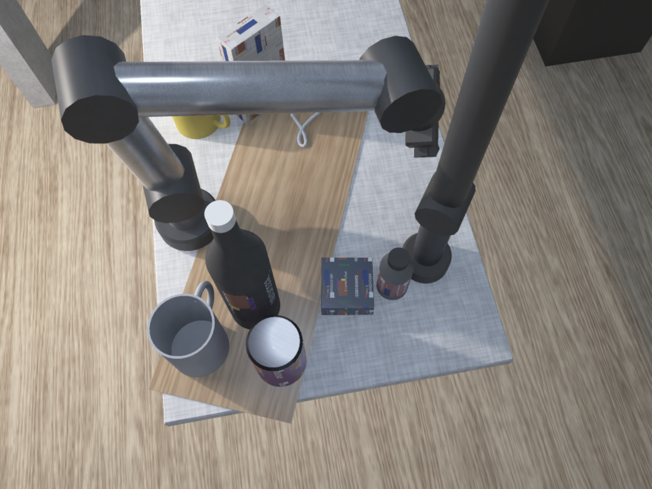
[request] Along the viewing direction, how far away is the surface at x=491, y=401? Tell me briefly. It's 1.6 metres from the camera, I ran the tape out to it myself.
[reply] Depth: 1.6 metres.
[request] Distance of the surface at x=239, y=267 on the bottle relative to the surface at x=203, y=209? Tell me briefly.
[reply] Straight line: 0.255 metres.
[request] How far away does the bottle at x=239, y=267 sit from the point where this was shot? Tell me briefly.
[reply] It's 0.665 metres away.
